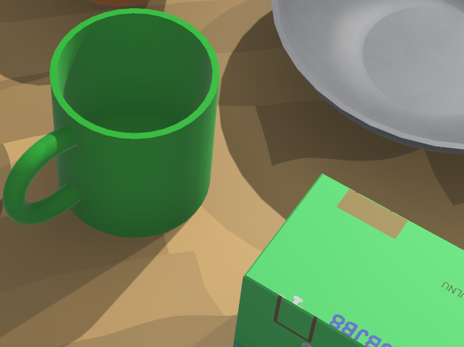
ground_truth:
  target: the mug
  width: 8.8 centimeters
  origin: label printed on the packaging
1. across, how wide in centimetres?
The stated value is 8.8 centimeters.
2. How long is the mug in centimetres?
12.7 centimeters end to end.
